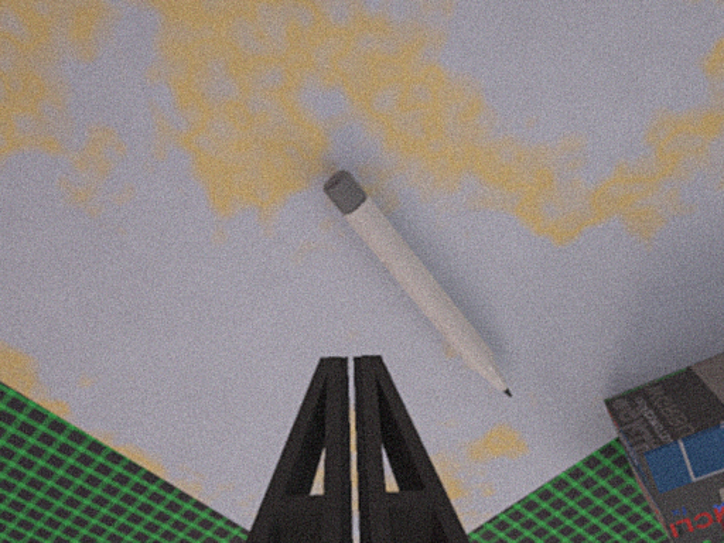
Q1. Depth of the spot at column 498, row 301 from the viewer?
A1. 0.204 meters.

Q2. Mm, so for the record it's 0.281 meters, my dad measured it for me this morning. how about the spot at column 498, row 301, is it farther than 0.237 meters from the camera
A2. Yep.

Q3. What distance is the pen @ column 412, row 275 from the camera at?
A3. 0.257 meters.

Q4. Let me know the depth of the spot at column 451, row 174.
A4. 0.25 meters.

